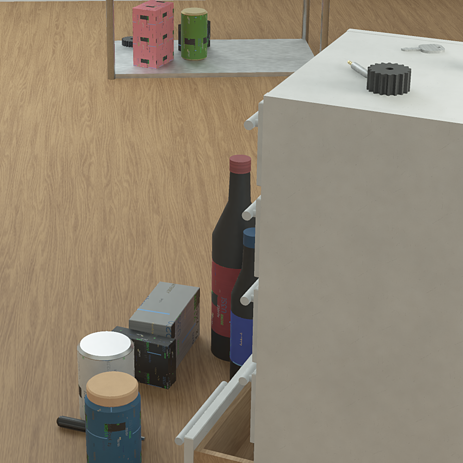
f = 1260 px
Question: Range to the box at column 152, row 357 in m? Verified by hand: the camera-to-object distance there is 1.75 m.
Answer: 1.75 m from the camera.

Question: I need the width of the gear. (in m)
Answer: 0.04 m

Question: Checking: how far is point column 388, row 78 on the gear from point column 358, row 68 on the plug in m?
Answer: It comes to 0.08 m.

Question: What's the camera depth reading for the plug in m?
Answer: The camera is 1.32 m from the plug.

